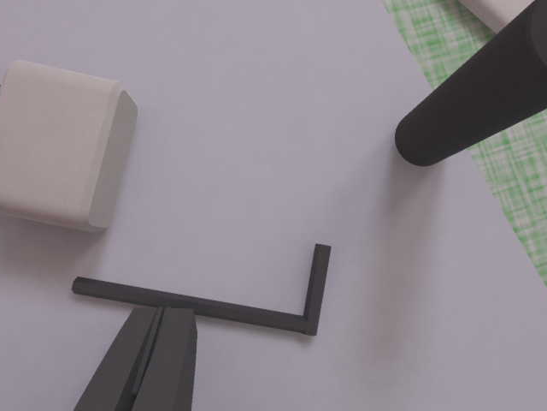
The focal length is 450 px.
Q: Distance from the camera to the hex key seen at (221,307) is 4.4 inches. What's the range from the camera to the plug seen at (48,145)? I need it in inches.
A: 3.9
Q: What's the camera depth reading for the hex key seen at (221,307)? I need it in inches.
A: 4.4
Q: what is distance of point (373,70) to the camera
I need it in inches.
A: 4.9
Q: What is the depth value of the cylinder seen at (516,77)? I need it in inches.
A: 2.7
